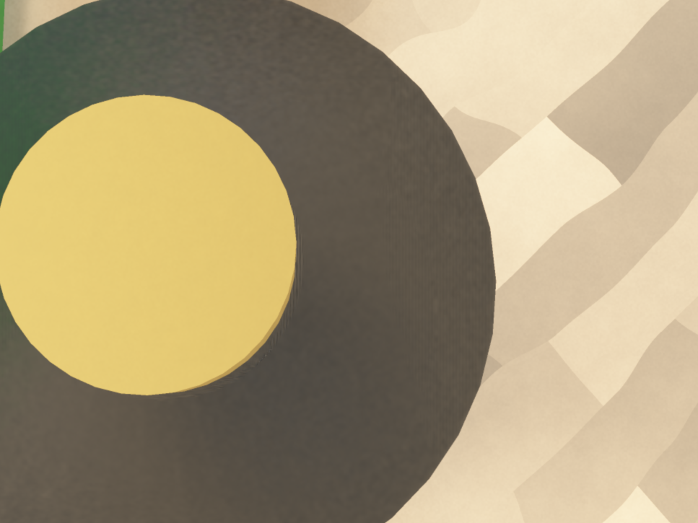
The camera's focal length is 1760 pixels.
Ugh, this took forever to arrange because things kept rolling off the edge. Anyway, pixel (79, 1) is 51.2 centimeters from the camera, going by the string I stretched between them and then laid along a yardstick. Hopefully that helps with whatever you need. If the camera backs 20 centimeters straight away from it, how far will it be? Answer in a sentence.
Going by the figure you gave, it's 71.2 centimeters.

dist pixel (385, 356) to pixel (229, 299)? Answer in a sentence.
I get 5.5 centimeters.

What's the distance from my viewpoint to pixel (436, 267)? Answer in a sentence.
That's 24.6 centimeters.

